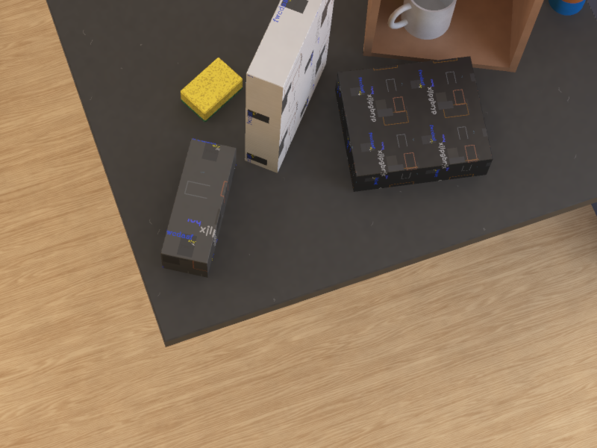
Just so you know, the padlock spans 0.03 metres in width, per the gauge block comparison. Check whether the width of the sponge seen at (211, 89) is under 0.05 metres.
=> no
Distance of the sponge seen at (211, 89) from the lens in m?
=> 2.31 metres
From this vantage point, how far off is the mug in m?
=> 2.31 metres
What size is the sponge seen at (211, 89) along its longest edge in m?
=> 0.09 metres
